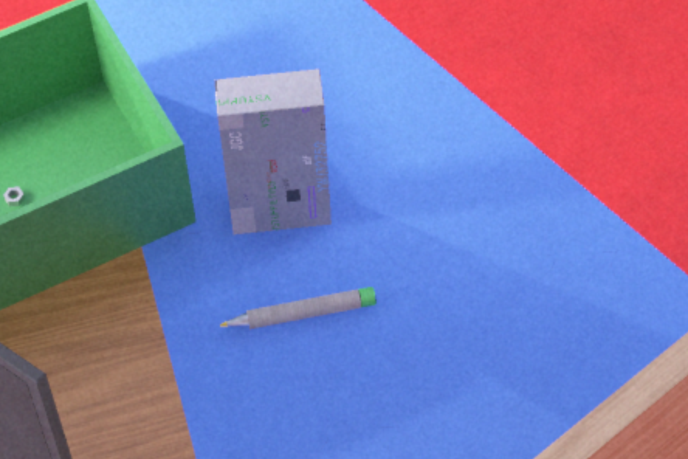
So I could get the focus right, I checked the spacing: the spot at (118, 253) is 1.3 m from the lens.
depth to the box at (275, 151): 1.2 m.
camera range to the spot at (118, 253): 1.3 m.
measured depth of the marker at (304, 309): 1.3 m.
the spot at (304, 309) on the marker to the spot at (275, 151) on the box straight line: 0.1 m.
